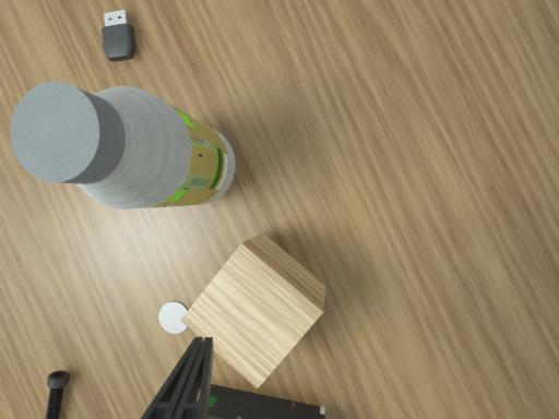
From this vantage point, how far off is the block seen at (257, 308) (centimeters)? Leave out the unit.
16.1

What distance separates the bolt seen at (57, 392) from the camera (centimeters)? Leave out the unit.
22.5

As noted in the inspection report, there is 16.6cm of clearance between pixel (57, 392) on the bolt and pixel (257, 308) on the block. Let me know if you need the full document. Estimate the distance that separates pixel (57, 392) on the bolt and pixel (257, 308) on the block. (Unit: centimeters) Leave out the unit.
16.6

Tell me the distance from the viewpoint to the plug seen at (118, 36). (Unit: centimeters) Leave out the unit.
21.3

